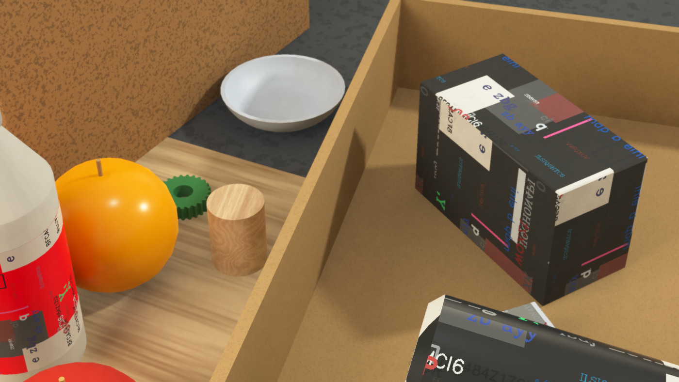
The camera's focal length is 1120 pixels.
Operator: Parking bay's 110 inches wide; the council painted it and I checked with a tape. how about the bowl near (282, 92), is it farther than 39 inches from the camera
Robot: no
